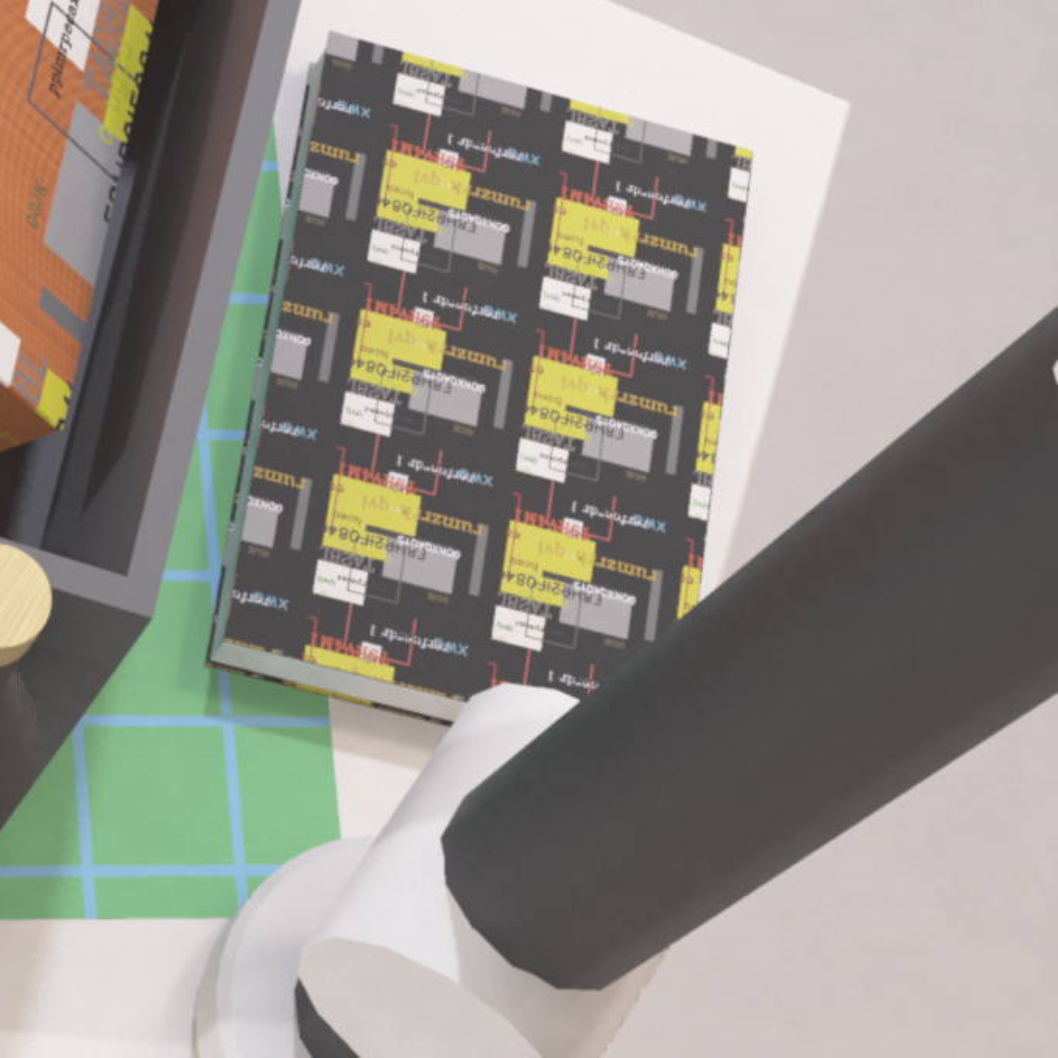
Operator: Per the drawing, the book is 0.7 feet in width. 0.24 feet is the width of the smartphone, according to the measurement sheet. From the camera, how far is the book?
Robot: The camera is 6.3 feet from the book.
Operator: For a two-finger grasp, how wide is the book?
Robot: 0.7 feet
